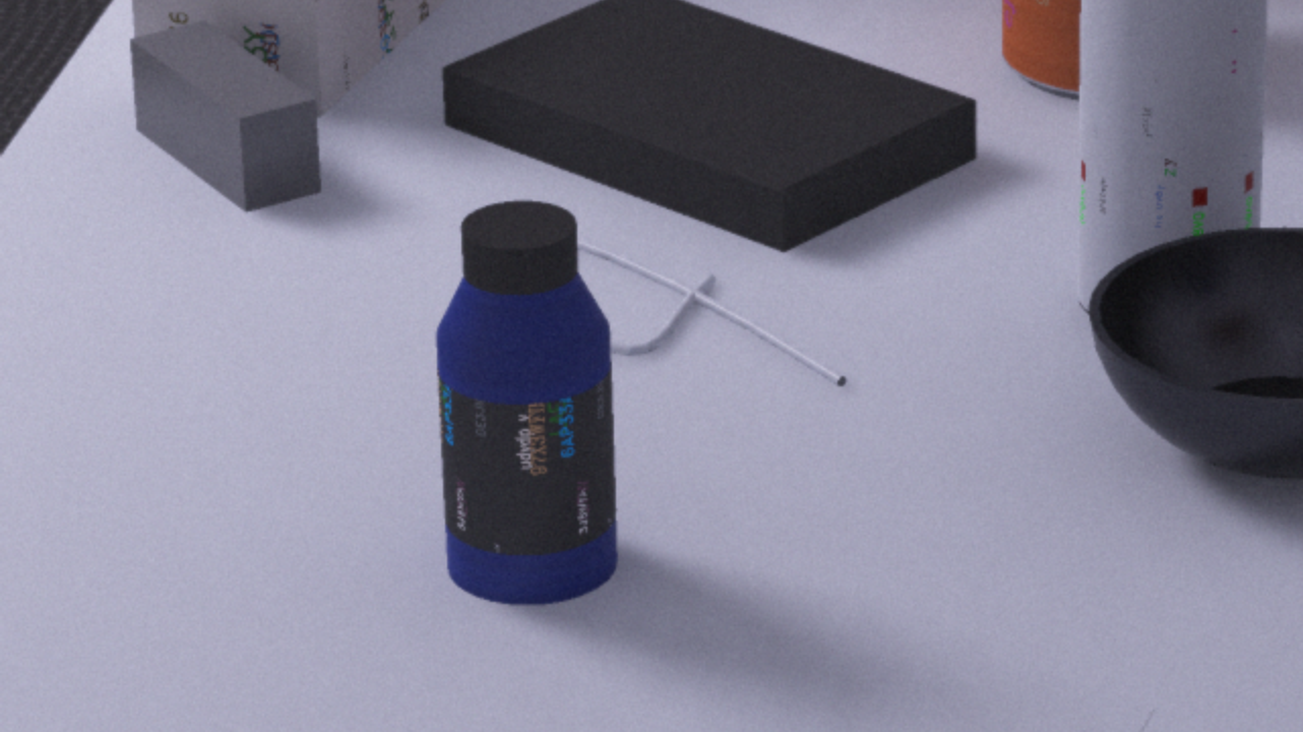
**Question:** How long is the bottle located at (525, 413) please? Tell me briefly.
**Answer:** Roughly 11cm.

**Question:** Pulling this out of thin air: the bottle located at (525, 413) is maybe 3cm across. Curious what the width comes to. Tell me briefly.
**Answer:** Approximately 4cm.

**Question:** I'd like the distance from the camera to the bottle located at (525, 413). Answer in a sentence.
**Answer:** It's 129cm away.

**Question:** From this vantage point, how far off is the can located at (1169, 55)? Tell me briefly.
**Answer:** Close to 140cm.

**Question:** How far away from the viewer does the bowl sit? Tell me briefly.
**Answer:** Close to 142cm.

